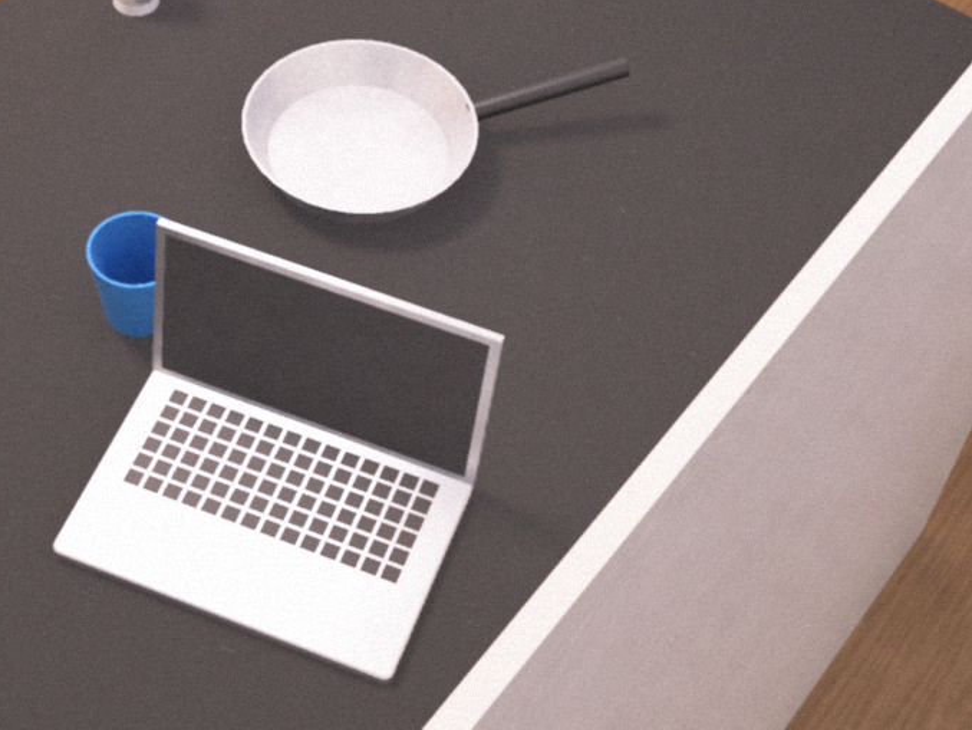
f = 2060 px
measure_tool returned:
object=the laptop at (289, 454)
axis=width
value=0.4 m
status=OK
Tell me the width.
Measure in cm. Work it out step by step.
Real size = 40.0 cm (your figure)
There's nothing to calculate: the width is 40.0 cm.
